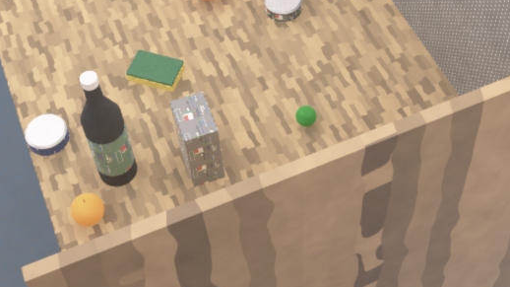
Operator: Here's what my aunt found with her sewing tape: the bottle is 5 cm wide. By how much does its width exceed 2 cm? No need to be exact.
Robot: That would be 3 cm.
